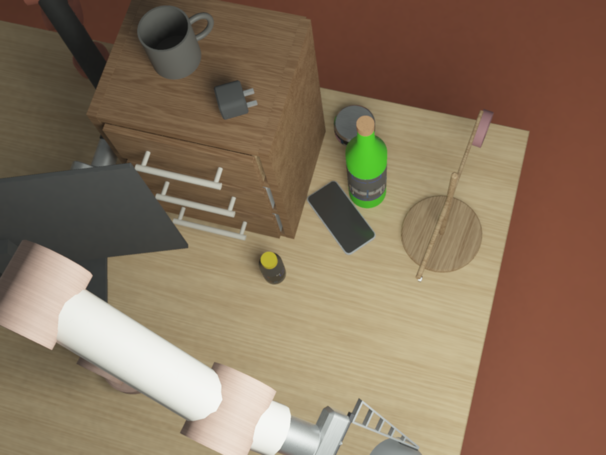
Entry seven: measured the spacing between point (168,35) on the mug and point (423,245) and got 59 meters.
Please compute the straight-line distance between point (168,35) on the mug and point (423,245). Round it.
Roughly 0.6 meters. The 59 meters figure must have the wrong number or unit.
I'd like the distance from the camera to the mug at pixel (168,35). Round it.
1.3 meters
